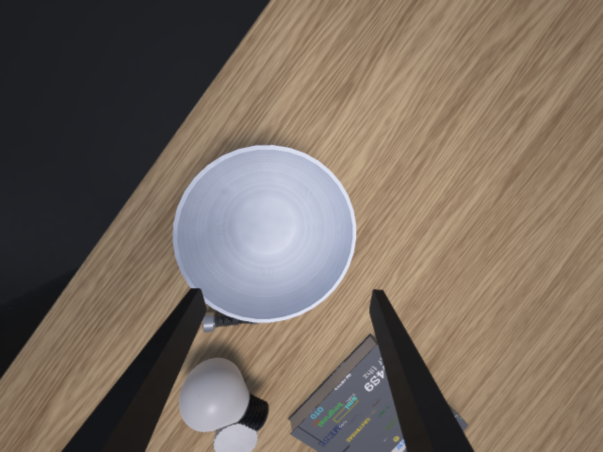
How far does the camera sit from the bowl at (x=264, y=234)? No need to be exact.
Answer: 23 cm.
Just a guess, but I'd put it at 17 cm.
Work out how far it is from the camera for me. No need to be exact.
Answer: 23 cm.
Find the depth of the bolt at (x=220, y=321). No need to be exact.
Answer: 23 cm.
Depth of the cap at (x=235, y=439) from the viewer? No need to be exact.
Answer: 24 cm.
